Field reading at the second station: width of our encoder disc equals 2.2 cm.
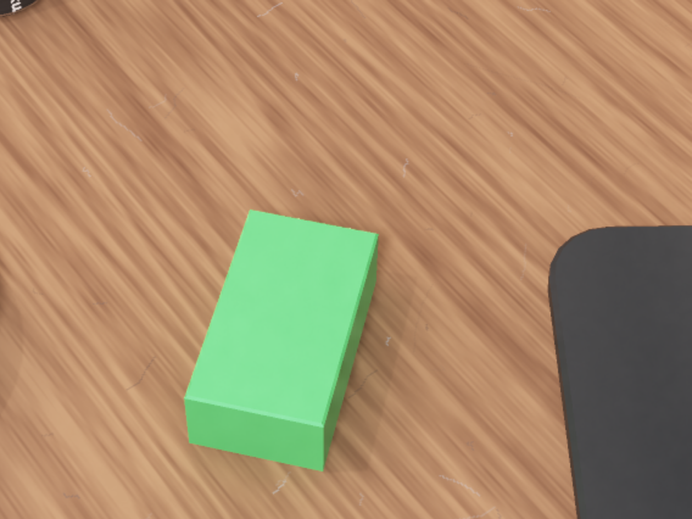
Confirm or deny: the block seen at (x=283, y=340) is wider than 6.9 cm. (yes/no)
No
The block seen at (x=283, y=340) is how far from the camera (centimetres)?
~57.1 cm
